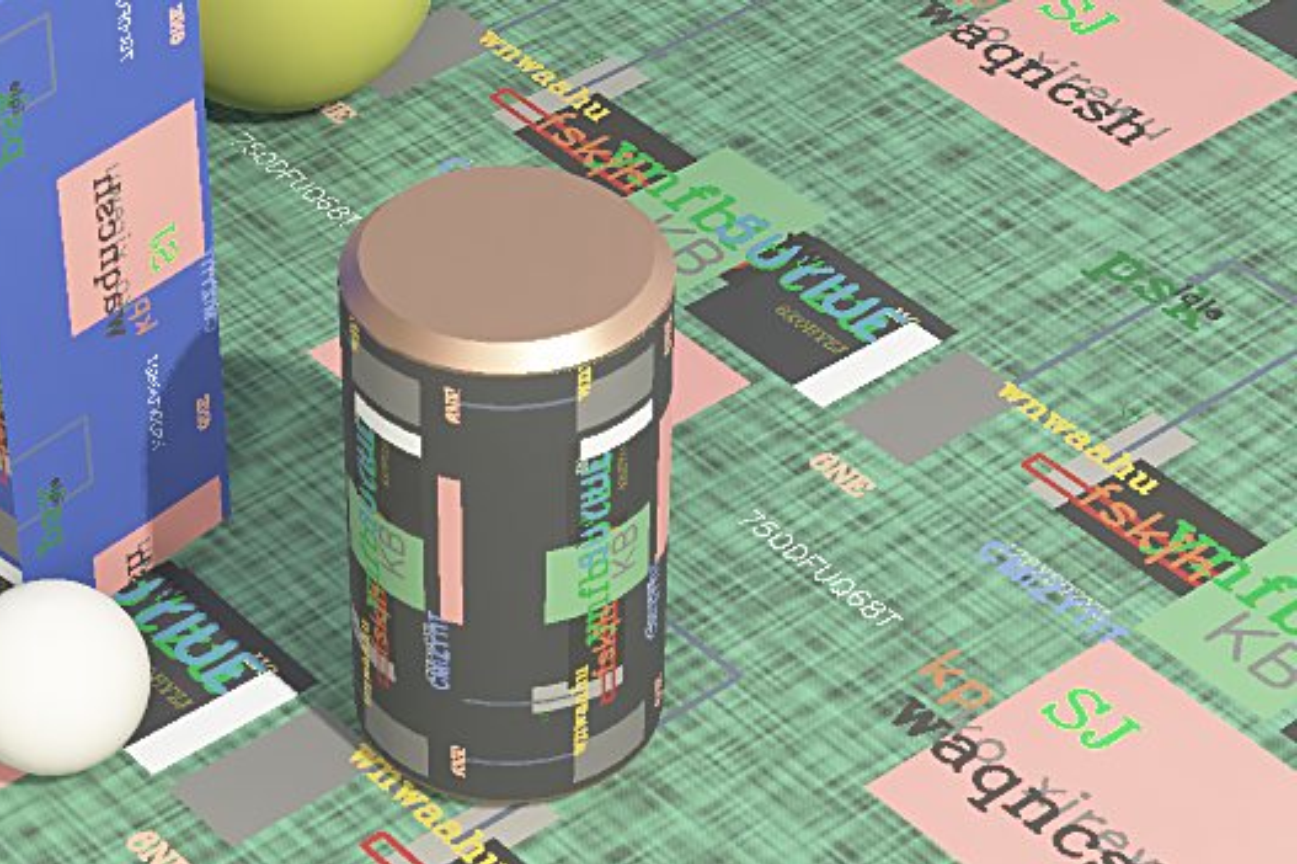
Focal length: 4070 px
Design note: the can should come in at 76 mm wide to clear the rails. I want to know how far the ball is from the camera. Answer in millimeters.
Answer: 832 mm
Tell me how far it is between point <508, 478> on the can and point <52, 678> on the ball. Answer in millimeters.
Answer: 110 mm
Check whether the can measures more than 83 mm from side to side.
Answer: no
